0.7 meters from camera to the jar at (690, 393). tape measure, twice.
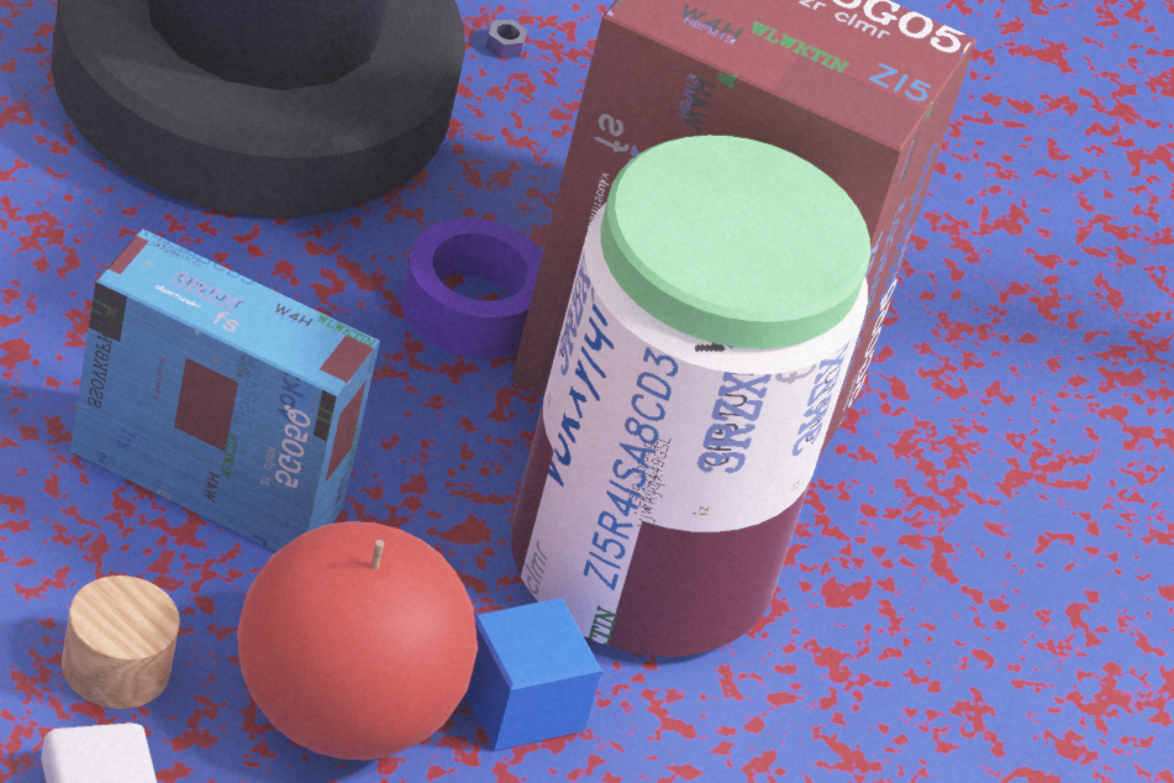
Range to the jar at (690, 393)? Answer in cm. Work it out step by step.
Distance from the camera ≈ 70.0 cm (from the question)
No estimate is needed, so the answer is 70.0 cm.
